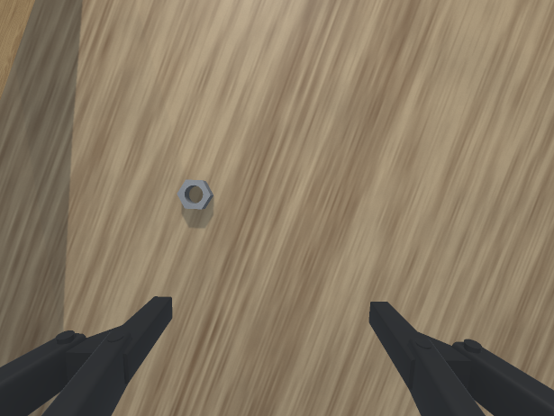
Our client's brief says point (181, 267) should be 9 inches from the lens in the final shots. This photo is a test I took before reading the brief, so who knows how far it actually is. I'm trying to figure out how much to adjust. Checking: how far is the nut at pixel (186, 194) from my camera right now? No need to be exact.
I'd say 7 inches.

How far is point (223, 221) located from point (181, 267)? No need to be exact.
Estimated: 2 inches.

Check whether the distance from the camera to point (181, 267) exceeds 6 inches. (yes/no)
yes

